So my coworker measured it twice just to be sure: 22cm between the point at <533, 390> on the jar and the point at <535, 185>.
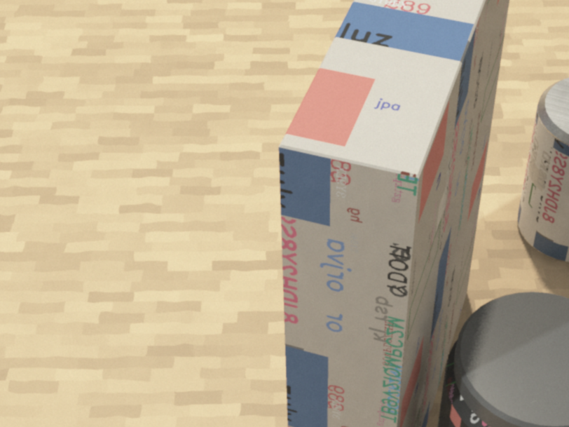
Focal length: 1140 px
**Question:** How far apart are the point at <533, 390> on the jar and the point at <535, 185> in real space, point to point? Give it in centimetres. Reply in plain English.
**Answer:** From the point at <533, 390> on the jar to the point at <535, 185> it is 22 centimetres.

